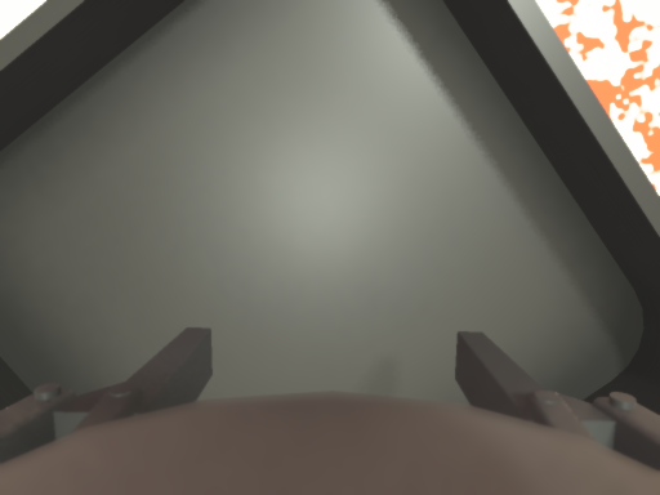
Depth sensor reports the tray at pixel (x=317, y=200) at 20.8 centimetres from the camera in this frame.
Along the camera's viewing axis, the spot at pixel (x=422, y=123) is 20.3 centimetres out.
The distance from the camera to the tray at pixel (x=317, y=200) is 20.8 centimetres.
